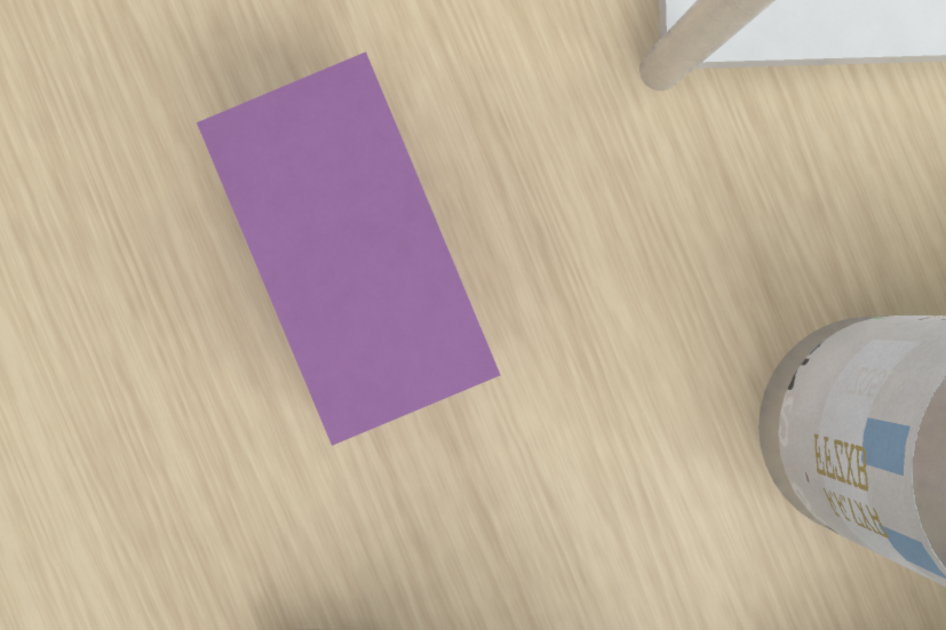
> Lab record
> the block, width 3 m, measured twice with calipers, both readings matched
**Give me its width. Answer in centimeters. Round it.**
3 m can't be right. It looks like about 3 cm.

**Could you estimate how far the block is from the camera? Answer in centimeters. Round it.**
23 cm

